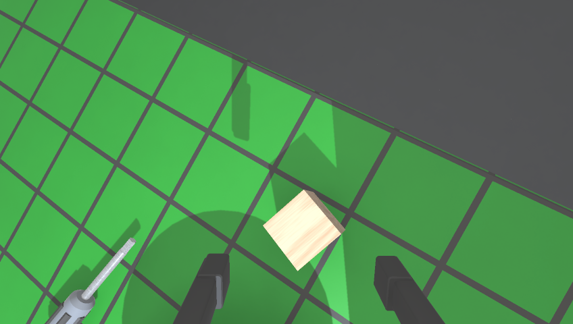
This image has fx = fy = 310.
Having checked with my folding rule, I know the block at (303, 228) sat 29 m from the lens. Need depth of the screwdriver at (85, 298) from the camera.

0.217 m

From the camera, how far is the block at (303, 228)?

It looks closer to 0.166 m, so I'd double-check that 29 m.

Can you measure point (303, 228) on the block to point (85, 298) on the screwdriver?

0.17 m

